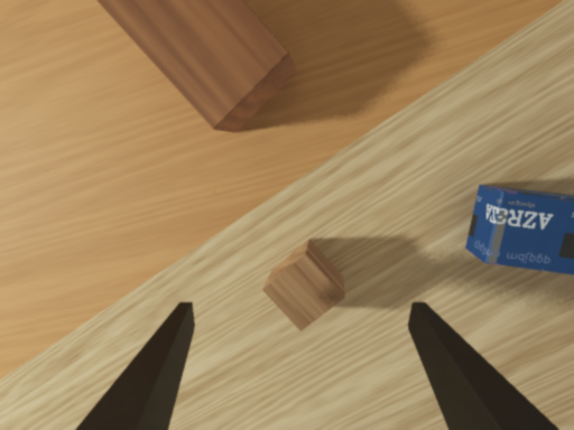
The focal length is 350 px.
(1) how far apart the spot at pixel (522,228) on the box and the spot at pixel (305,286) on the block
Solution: 9.2 centimetres or so.
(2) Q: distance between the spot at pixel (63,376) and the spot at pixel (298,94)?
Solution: It's about 21.8 centimetres.
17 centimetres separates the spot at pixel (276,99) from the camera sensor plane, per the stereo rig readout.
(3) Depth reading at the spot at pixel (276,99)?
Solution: It's 17 centimetres away.
